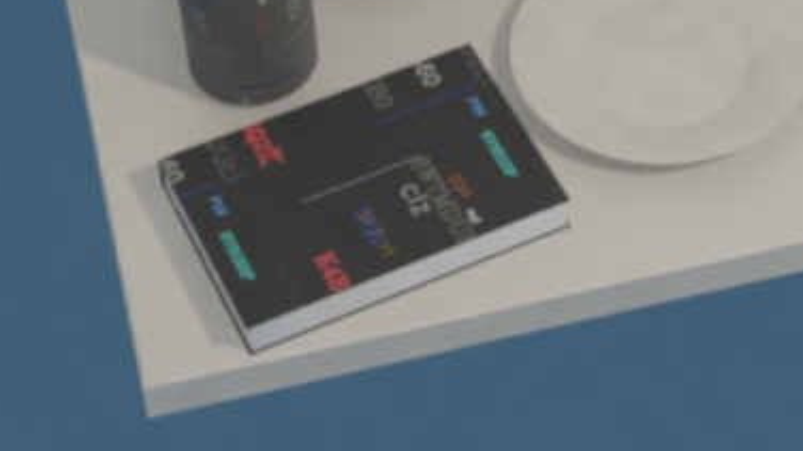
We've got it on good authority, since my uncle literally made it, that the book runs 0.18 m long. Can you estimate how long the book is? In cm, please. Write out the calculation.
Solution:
Actual size = 18.0 cm (as stated)
So the length is 18.0 cm.
